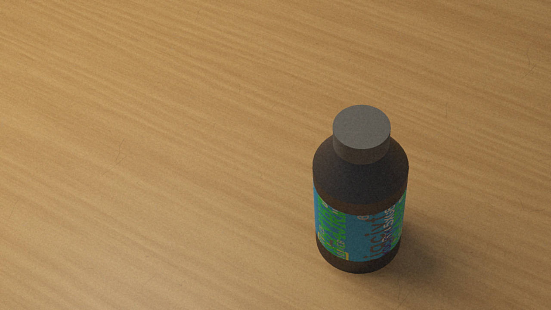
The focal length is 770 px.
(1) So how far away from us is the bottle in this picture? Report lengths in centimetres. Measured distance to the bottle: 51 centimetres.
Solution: 51
